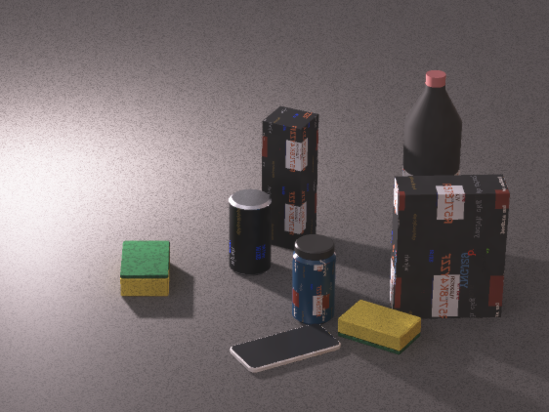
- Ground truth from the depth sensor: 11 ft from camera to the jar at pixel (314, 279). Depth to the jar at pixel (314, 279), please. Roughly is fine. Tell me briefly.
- 11 ft from the camera.
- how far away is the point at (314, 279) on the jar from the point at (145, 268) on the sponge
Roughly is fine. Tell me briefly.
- Straight line: 1 ft.
